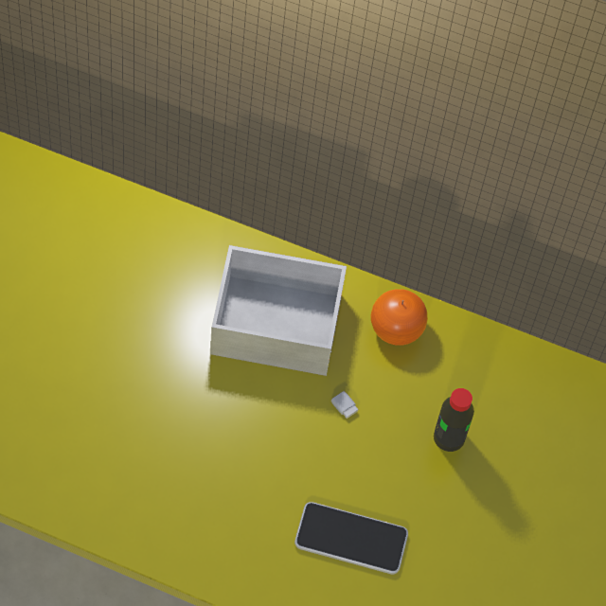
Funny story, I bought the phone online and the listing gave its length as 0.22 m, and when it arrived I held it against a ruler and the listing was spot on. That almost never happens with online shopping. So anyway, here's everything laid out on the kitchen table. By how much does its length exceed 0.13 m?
0.09 m

